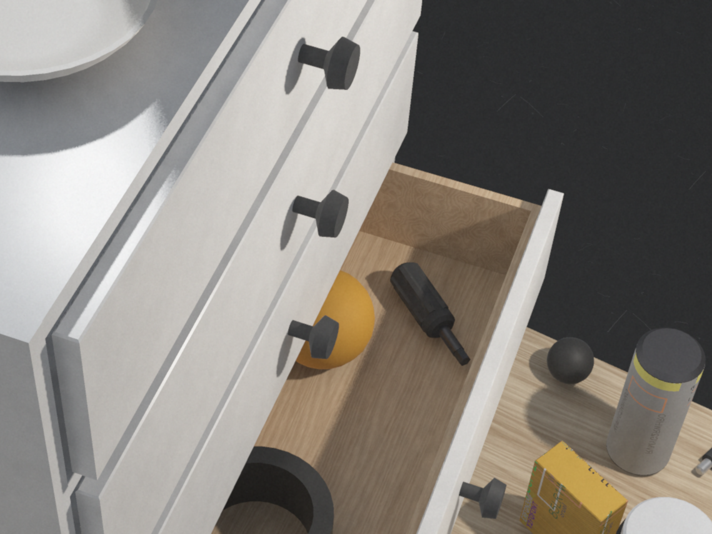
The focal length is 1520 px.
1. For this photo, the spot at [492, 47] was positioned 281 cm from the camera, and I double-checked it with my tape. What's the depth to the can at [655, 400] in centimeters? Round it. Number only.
116
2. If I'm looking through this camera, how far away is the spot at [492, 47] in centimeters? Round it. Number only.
281
